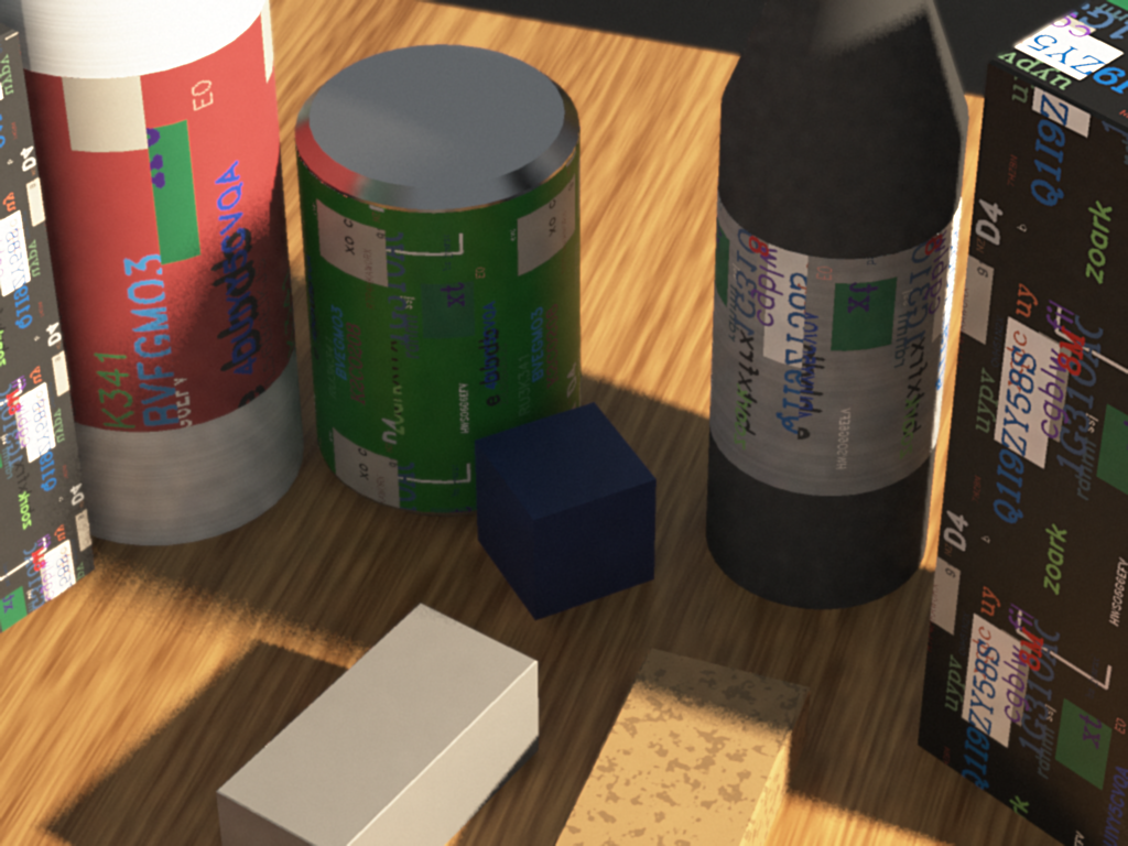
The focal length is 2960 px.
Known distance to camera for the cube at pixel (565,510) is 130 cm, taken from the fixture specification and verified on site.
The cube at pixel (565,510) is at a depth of 130 cm.
